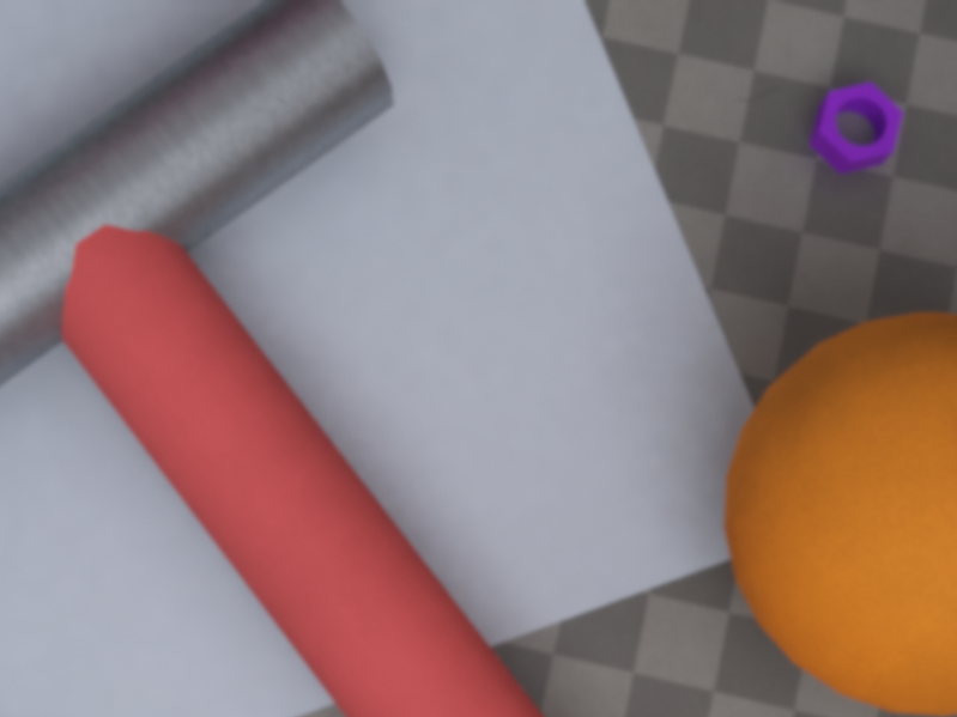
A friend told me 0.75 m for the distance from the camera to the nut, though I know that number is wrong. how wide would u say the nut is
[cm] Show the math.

Distance from the camera ≈ 35.4 cm
Endpoints: (824, 99), (886, 157)
Apparent size = √((886 - 824)² + (157 - 99)²) = 85 px
Focal length ≈ 2100 px
Physical size = distance from the camera · apparent size / focal length = 35.4 · 85 / 2100 = 1.4 cm
